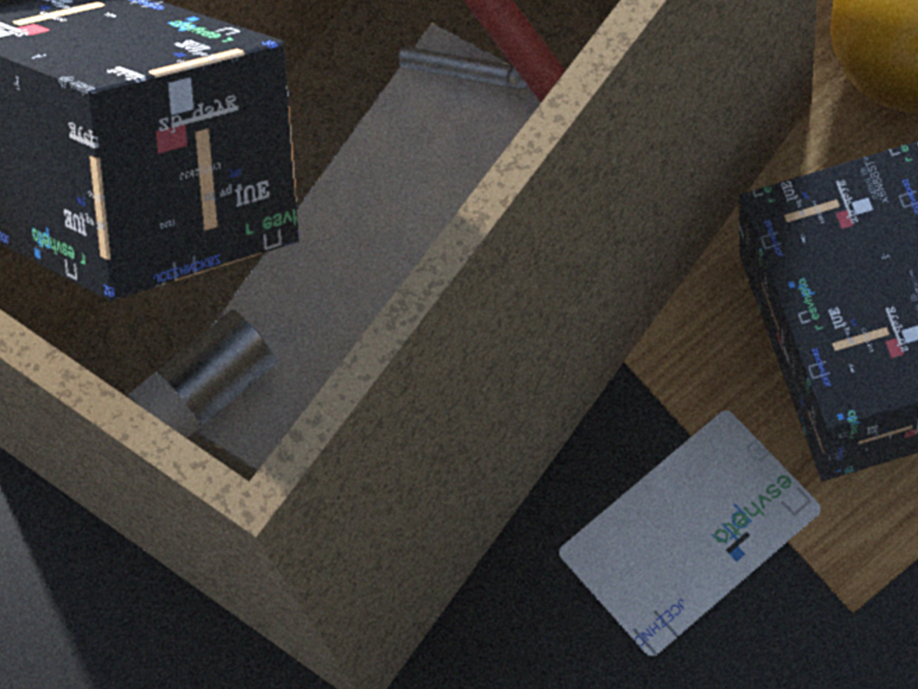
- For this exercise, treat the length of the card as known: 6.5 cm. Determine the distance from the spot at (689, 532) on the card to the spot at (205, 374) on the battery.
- around 14.5 cm
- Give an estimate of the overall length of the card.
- 6.5 cm
